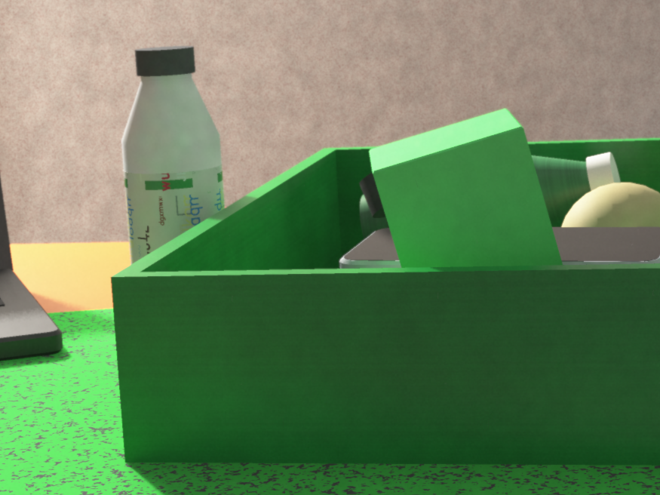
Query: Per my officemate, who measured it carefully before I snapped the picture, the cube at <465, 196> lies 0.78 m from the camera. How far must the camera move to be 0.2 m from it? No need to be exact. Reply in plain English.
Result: Going by the figure you gave, it's 0.58 m.
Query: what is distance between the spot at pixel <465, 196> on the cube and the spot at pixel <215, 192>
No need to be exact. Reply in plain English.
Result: 0.26 m
